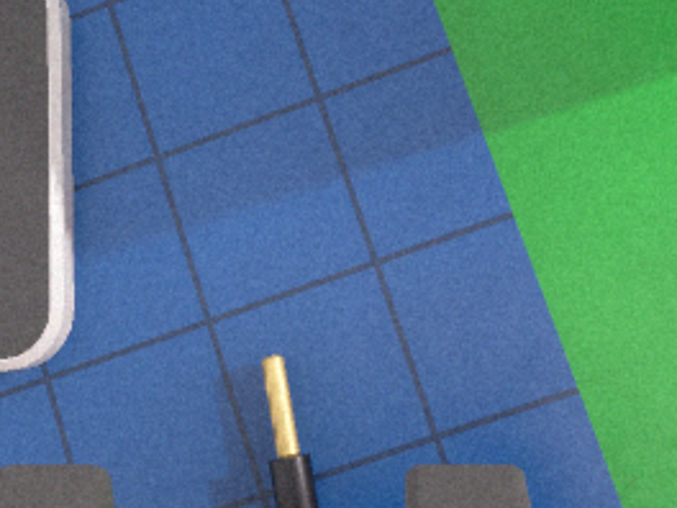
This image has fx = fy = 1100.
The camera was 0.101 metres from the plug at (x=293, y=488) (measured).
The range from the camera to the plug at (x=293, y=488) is 0.101 metres.
